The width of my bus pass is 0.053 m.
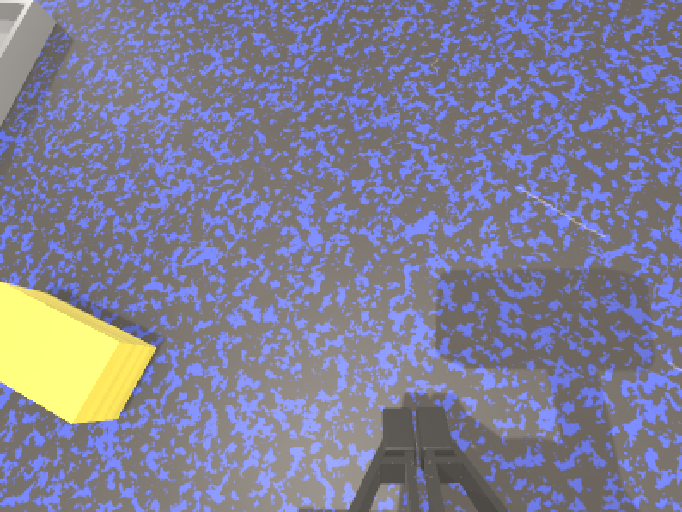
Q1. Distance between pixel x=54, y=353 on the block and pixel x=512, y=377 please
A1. 0.154 m

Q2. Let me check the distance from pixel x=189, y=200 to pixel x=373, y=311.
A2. 0.094 m

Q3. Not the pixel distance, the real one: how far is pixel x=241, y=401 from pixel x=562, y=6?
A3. 0.211 m

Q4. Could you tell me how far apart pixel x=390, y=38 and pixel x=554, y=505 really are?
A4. 0.192 m

